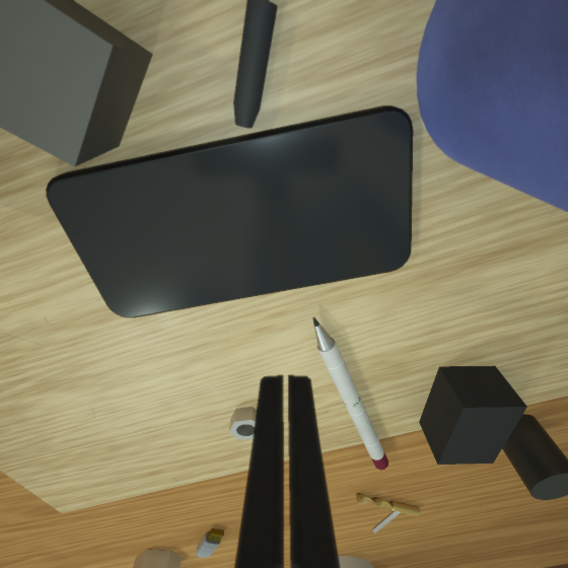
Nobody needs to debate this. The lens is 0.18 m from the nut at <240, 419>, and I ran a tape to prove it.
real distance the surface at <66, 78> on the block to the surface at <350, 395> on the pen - 0.16 m
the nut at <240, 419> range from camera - 0.18 m
